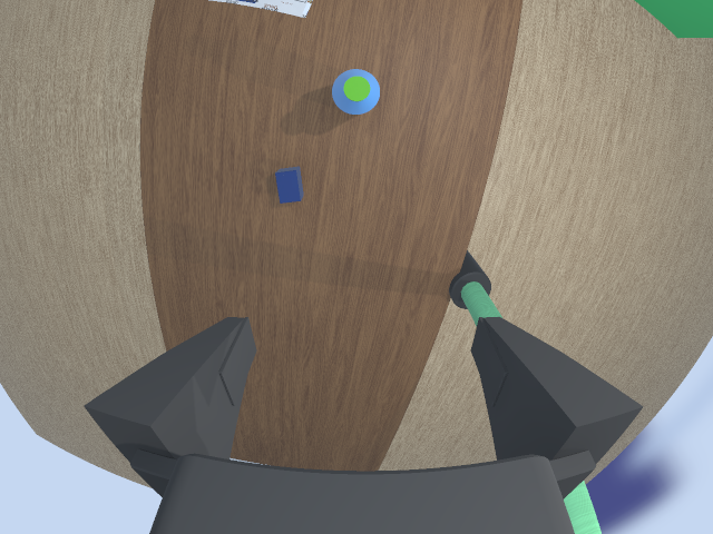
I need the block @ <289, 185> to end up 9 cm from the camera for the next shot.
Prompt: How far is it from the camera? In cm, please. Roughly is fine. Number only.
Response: 51

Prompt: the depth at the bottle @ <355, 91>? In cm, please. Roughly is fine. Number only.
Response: 33

